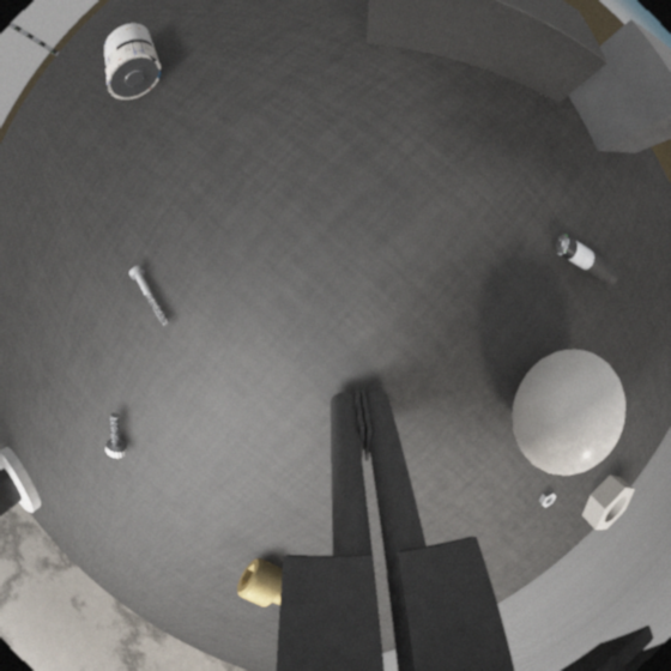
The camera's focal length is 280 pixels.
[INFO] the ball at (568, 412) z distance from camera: 6.9 centimeters
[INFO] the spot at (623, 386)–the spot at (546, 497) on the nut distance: 8.7 centimeters
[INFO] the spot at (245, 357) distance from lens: 11.6 centimeters
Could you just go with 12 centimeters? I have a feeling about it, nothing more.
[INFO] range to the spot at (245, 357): 11.6 centimeters
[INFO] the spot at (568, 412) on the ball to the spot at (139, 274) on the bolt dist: 18.4 centimeters
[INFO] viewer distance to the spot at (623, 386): 10.9 centimeters
